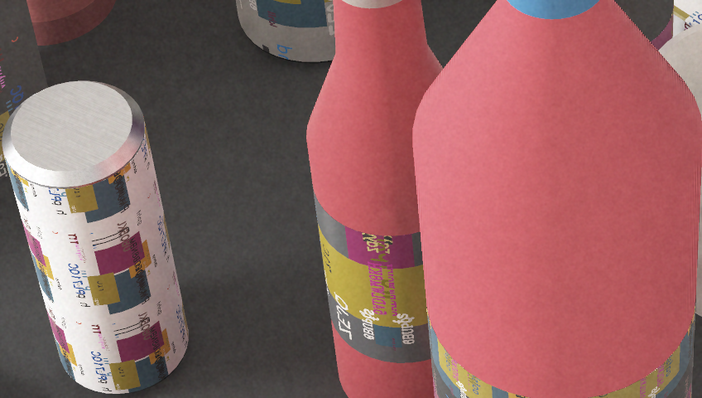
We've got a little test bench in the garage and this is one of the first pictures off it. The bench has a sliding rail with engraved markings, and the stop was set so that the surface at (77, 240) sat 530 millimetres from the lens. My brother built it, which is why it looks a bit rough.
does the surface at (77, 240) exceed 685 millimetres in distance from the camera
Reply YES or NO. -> NO
